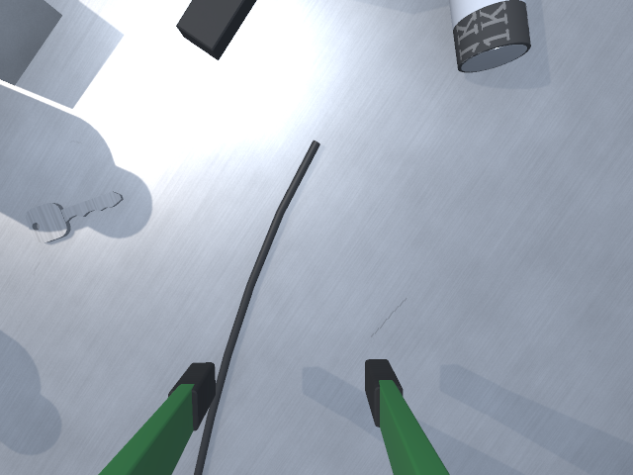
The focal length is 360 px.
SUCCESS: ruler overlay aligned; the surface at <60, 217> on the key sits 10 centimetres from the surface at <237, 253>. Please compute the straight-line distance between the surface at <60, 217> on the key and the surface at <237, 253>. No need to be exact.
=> 10 centimetres
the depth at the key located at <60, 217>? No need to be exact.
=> 20 centimetres
